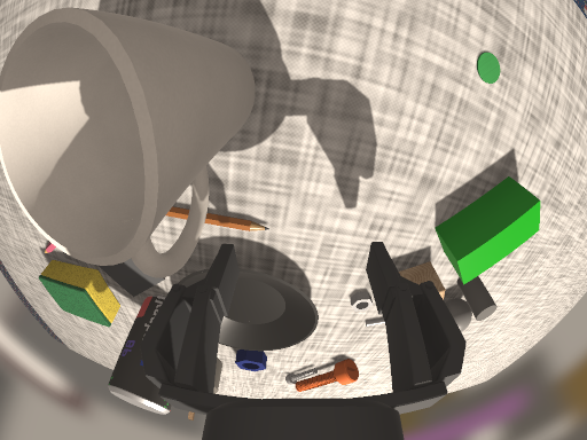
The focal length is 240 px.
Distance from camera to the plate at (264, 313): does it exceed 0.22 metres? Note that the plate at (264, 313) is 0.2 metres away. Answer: no
